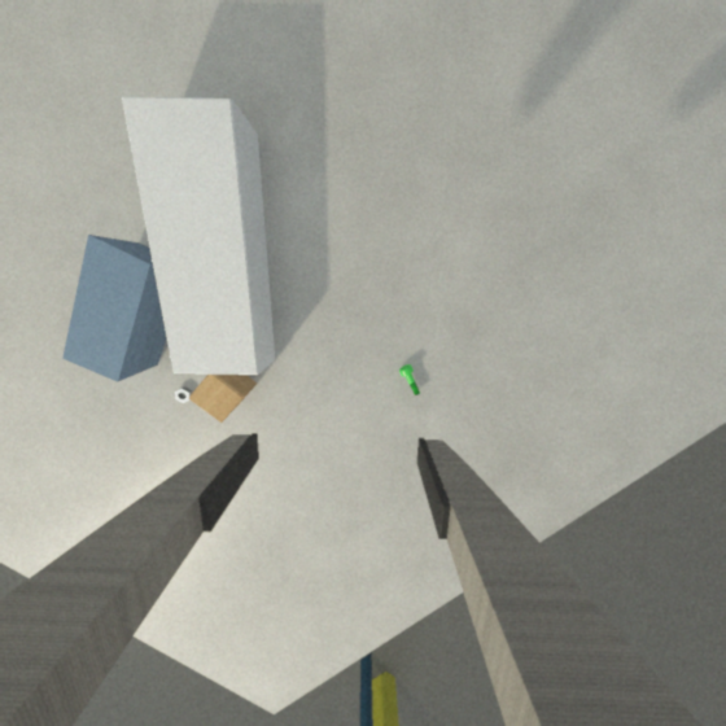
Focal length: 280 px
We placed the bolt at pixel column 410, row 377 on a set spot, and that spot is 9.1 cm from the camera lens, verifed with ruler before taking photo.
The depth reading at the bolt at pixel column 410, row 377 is 9.1 cm.
